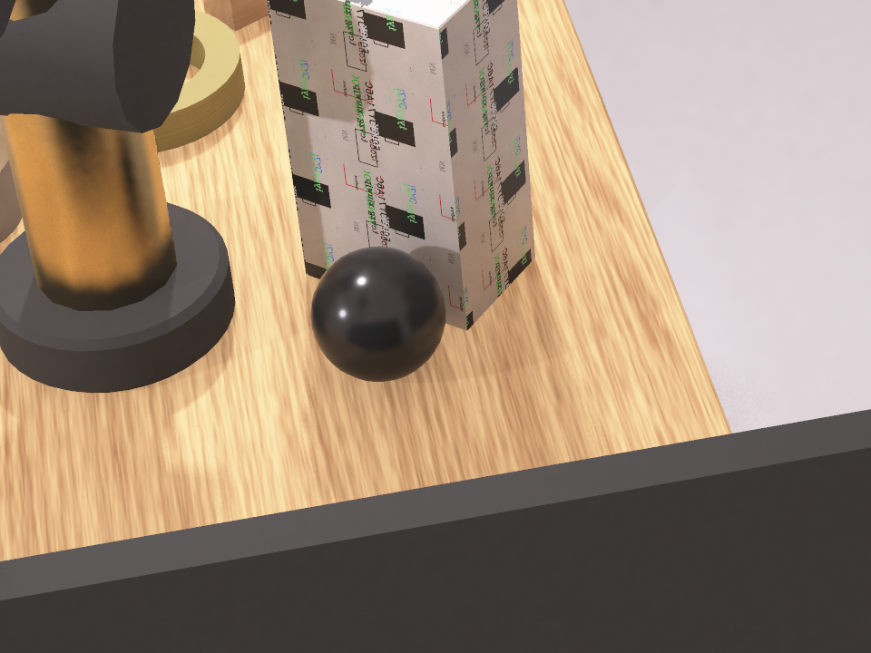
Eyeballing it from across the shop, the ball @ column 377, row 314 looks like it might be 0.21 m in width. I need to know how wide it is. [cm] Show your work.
Depth ≈ 127.2 cm
Endpoints: (310, 314), (445, 314)
Span in pixels = 445 − 310 = 135 px
Focal length ≈ 2610 px
Physical span = depth × span in pixels ÷ focal length = 127.2 × 135 ÷ 2610 = 6.6 cm
